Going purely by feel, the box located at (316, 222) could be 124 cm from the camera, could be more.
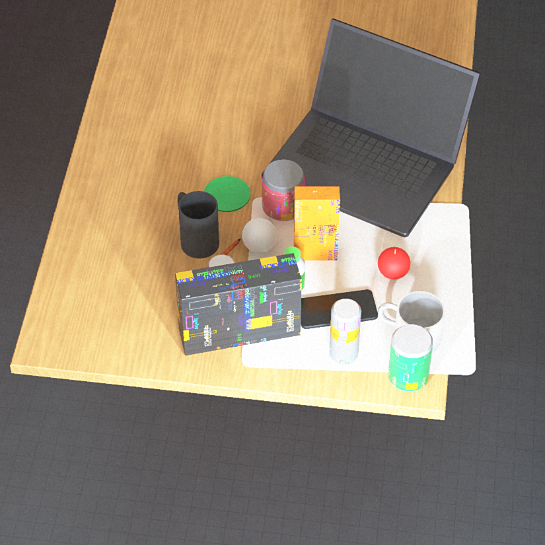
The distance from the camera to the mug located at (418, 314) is 305 cm.
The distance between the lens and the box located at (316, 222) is 307 cm.
